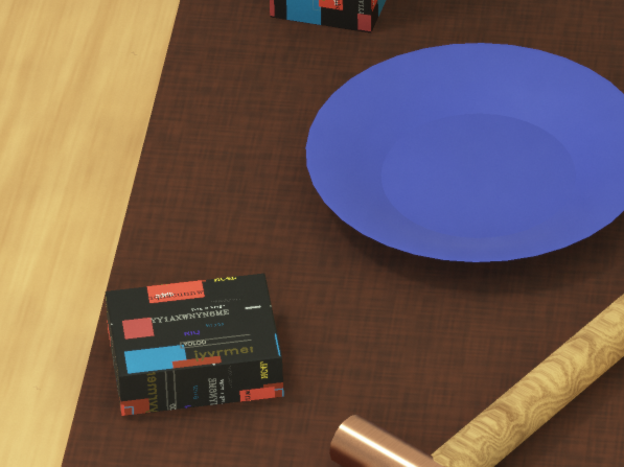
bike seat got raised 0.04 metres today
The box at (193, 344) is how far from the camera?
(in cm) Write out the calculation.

Physical span: about 8.4 cm
Endpoints: (111, 353), (277, 334)
Span in pixels = sqrt((277 - 111)^2 + (353 - 334)^2) = 167 px
Focal length: about 4360 px
Distance = focal length * physical span / span in pixels = 4360 * 8.4 / 167 = 219.3 cm
